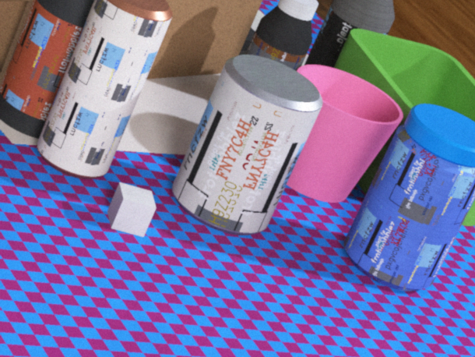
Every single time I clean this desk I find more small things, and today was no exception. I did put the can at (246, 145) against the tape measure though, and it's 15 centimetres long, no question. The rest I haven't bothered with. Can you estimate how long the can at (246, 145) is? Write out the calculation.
Physical size: about 15.0 cm, as given
There's nothing to calculate: the length is 15.0 cm.
